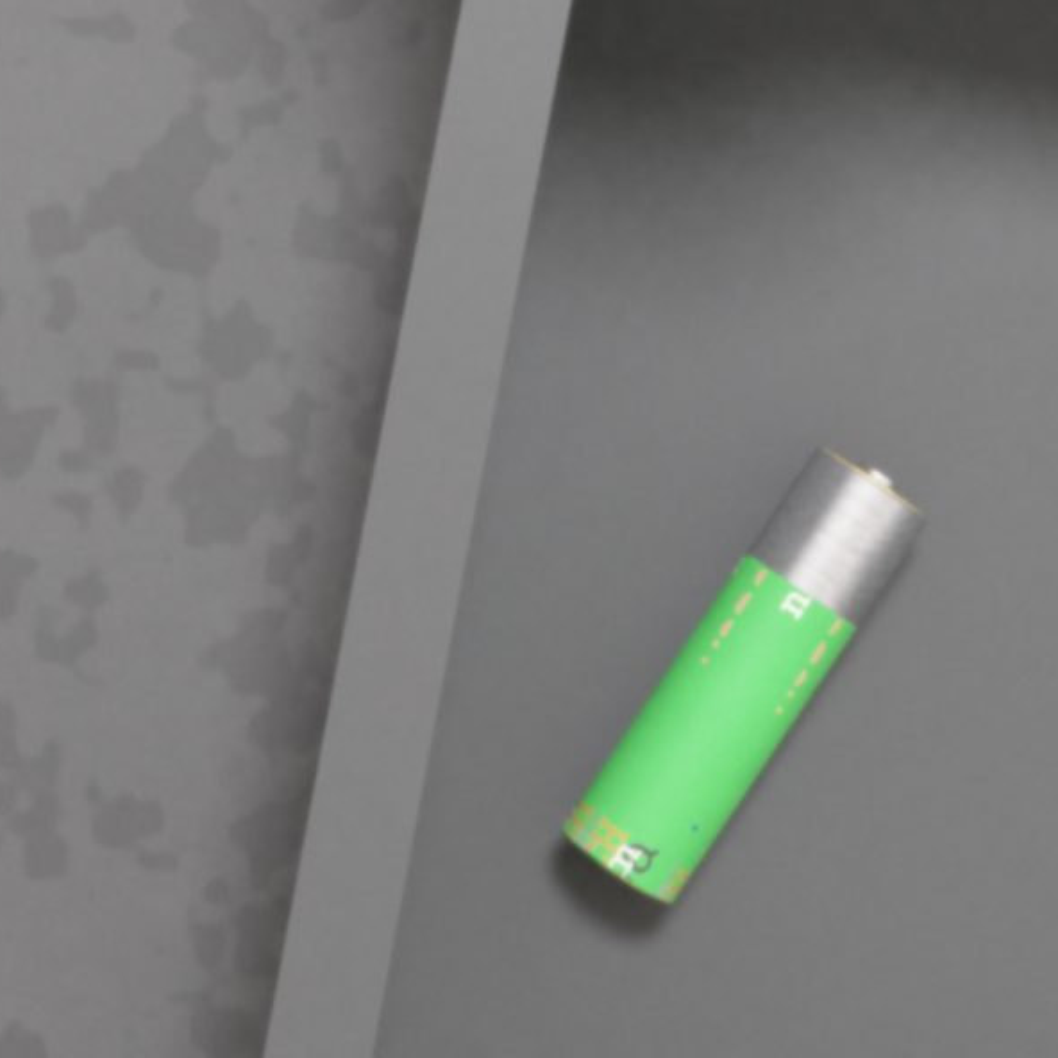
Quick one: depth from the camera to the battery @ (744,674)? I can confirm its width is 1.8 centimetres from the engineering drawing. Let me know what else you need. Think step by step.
Real size = 1.8 cm (given)
Opposite edges: (692, 635), (801, 708)
Size in pixels = √((801 - 692)² + (708 - 635)²) = 131 px
Focal length ≈ 5280 px
Depth = focal length × real size / size in pixels = 5280 × 1.8 / 131 = 72.5 cm
